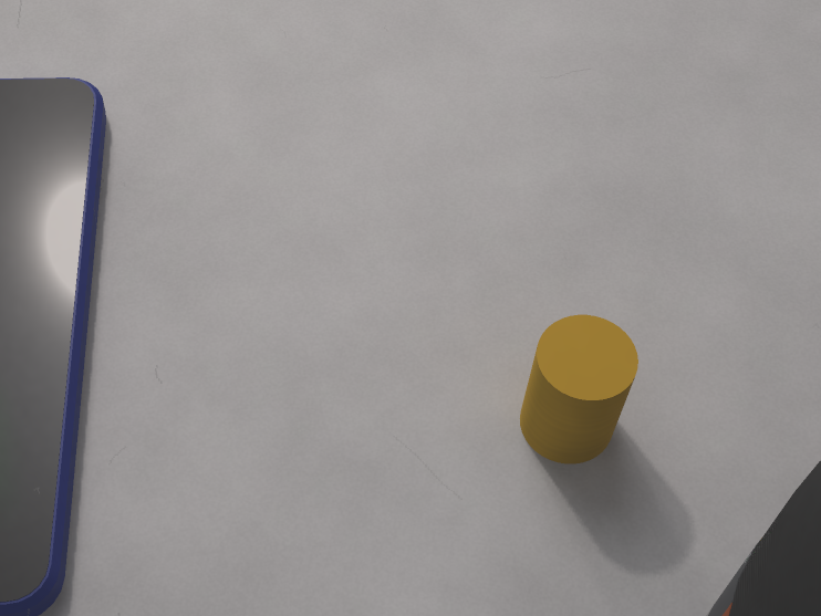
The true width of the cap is 0.019 m.
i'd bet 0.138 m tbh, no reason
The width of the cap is 0.019 m.
